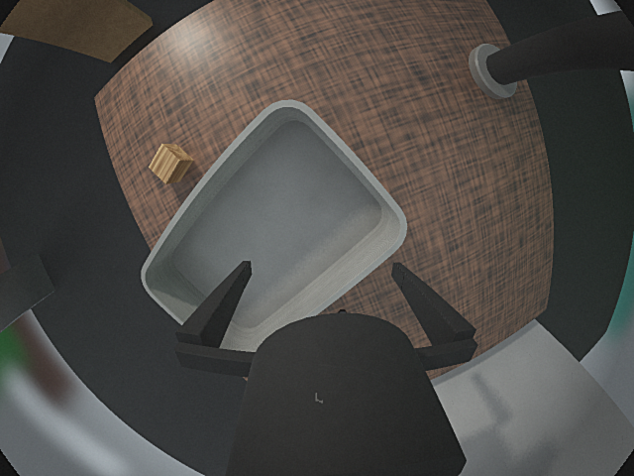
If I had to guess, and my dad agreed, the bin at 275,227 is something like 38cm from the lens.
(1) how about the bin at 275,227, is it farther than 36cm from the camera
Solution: no
